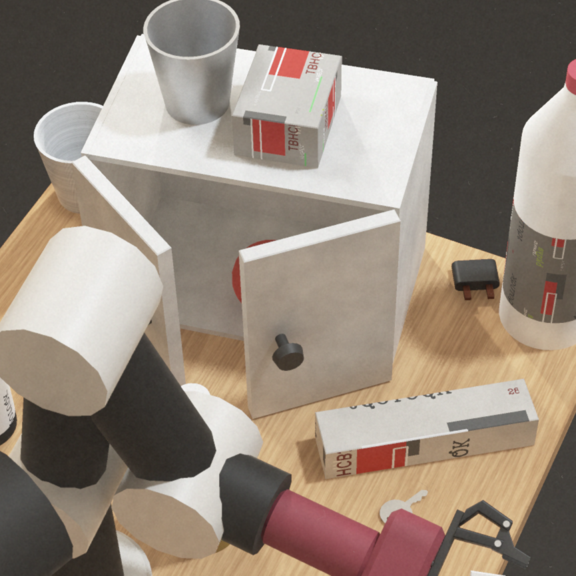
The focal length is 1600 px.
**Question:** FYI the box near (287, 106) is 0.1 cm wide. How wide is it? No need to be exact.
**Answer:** That 0.1 cm doesn't fit this picture. I'd estimate 0.1 m.

